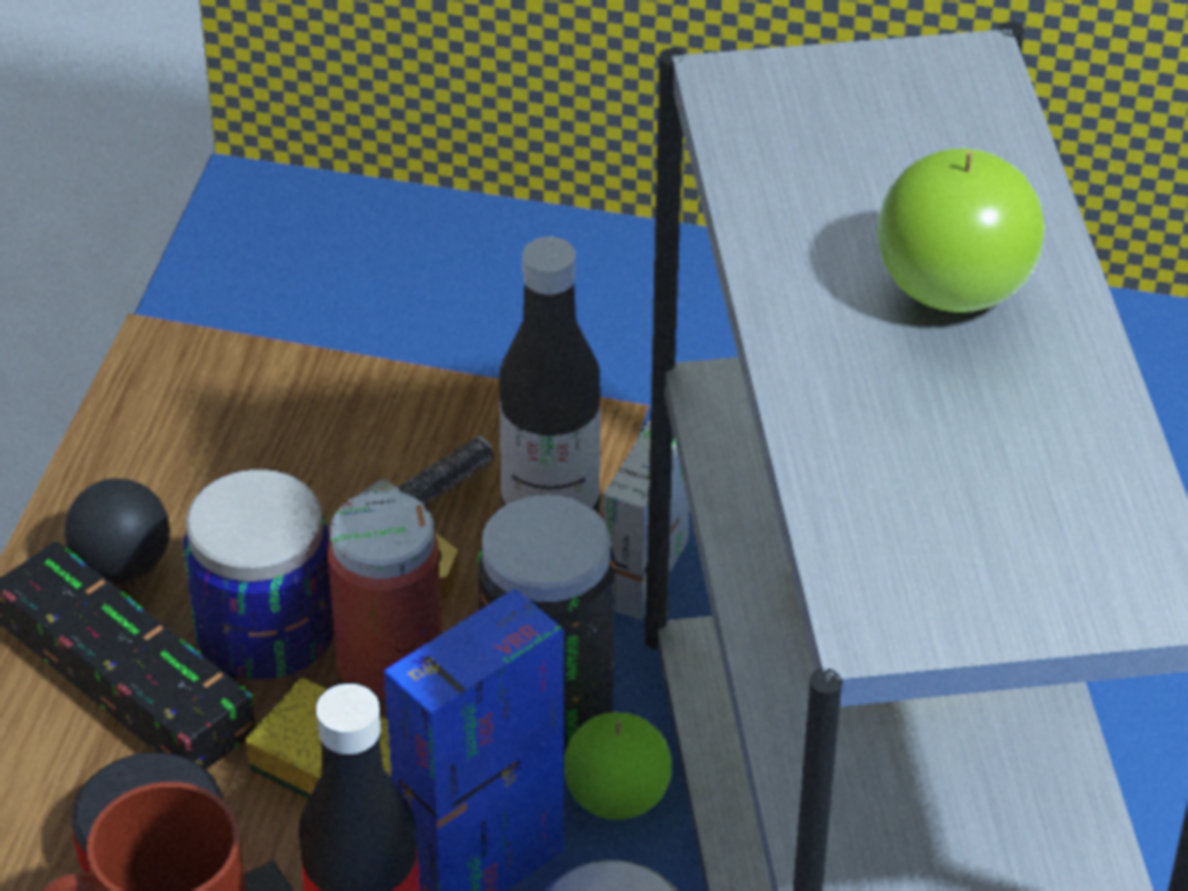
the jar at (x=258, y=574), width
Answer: Around 0.08 m.
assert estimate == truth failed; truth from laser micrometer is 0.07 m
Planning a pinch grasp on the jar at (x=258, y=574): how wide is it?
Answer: 0.07 m.
